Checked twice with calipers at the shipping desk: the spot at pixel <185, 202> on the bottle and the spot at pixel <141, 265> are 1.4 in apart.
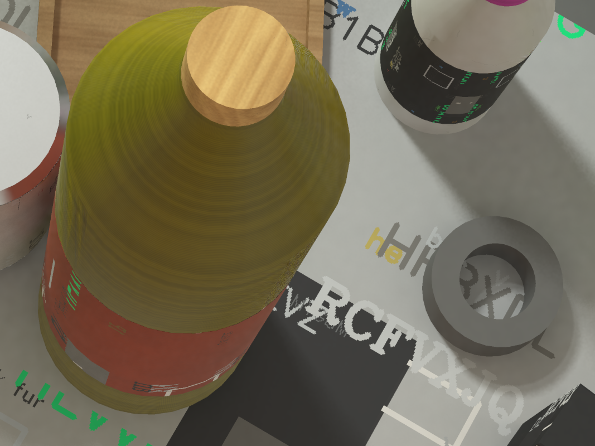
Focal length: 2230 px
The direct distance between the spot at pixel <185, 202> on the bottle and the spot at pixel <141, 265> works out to 1.4 in.
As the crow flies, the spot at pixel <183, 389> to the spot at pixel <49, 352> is 2.9 in.
